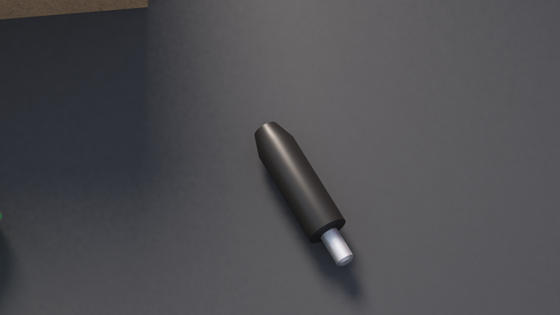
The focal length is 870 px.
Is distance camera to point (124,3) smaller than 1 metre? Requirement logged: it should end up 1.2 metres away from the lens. yep
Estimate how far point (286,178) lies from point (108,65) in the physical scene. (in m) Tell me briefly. A straight line from point (108,65) to point (286,178) would be 0.08 metres long.
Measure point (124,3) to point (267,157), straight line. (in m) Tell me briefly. Between point (124,3) and point (267,157), the distance is 0.08 metres.
